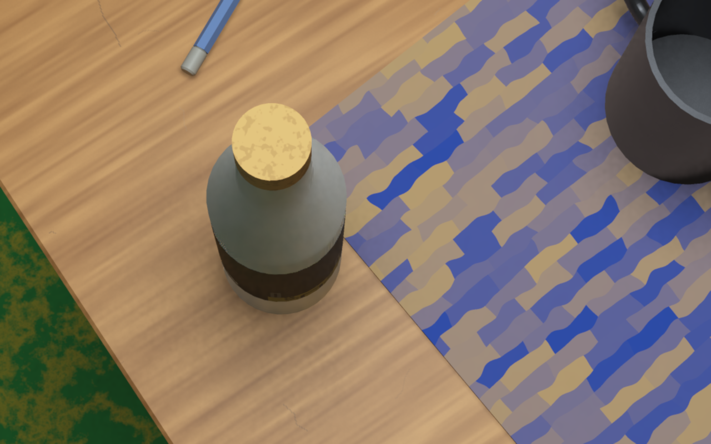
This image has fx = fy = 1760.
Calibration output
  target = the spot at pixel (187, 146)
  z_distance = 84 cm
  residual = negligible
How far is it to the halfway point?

42 cm

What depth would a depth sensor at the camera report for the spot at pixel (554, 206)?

84 cm

